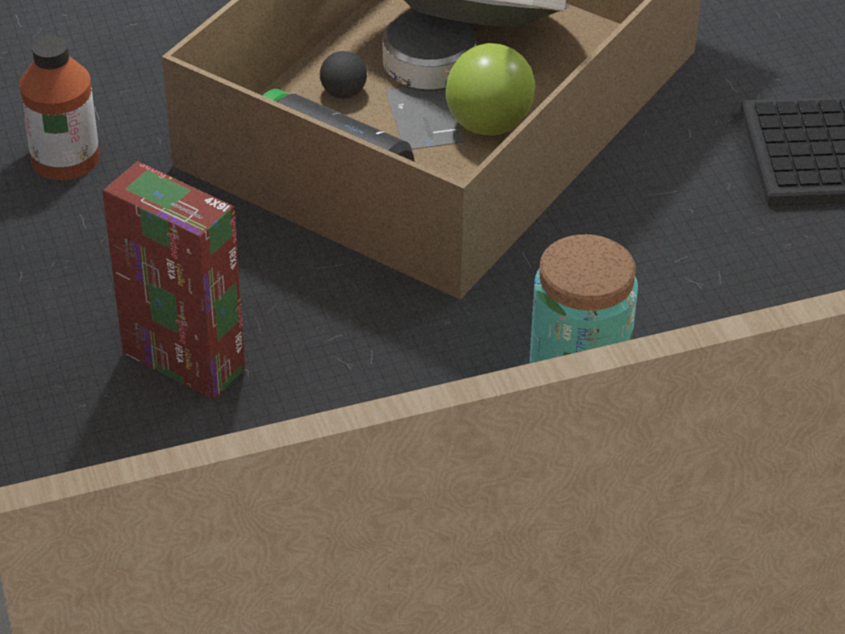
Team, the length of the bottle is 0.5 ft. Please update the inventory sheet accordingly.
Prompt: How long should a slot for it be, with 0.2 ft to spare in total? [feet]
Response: 0.7 ft.

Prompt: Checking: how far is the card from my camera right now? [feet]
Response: 7.2 ft.

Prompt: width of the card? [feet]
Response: 0.2 ft.

